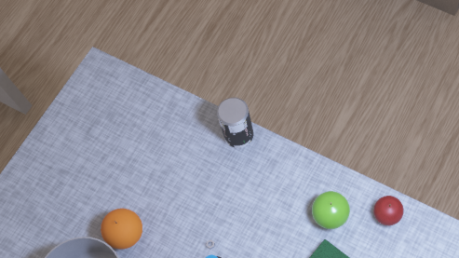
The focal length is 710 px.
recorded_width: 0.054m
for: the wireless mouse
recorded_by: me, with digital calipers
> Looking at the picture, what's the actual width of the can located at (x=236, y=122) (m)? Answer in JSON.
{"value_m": 0.06}
